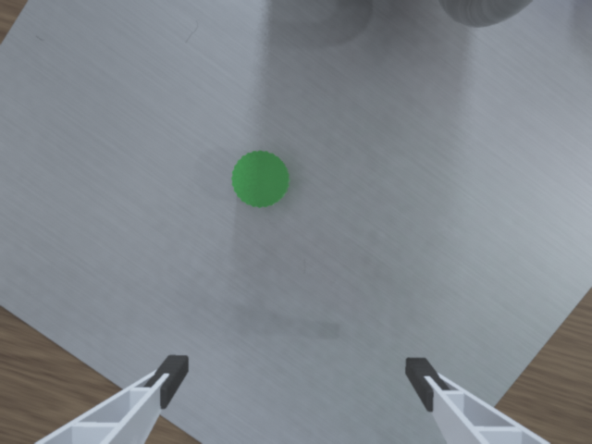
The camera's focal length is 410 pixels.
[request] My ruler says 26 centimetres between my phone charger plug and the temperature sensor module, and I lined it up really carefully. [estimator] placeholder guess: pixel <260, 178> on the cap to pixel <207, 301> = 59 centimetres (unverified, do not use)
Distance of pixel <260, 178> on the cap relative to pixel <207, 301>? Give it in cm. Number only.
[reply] 6.1
